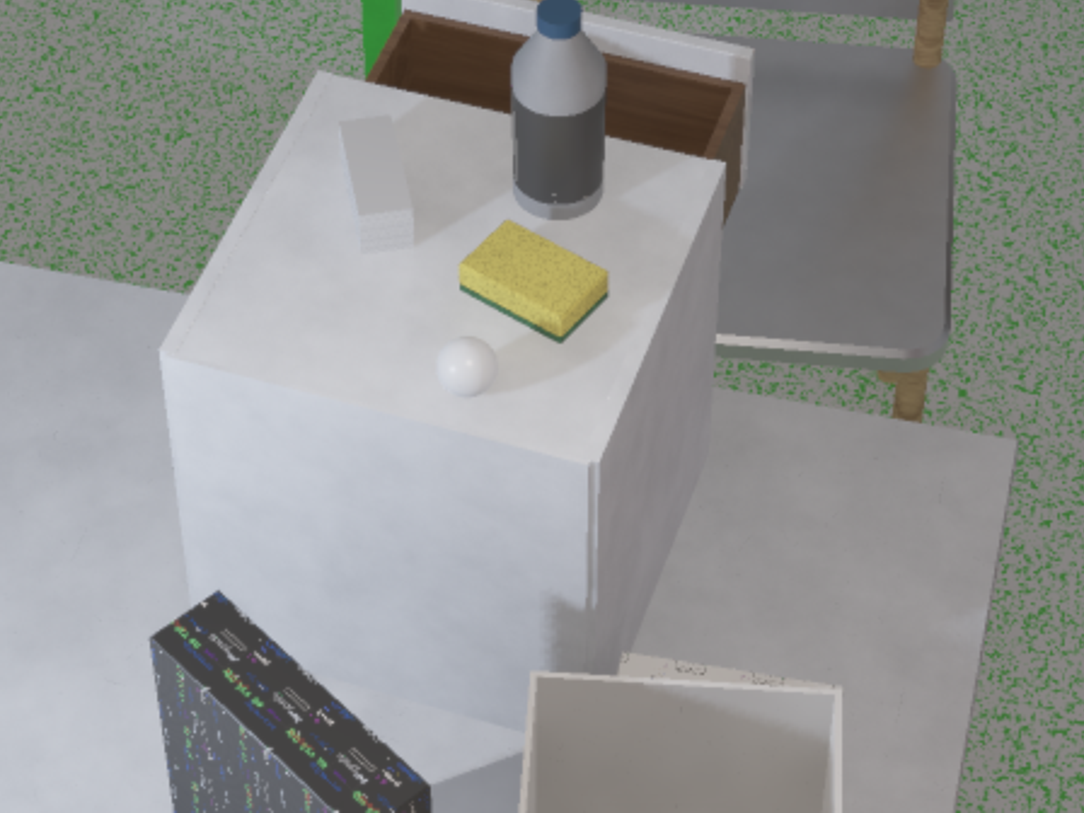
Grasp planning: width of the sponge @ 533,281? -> ~0.06 metres
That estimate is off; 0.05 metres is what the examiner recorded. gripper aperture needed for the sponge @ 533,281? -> 0.05 metres
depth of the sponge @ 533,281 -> ~1.77 metres
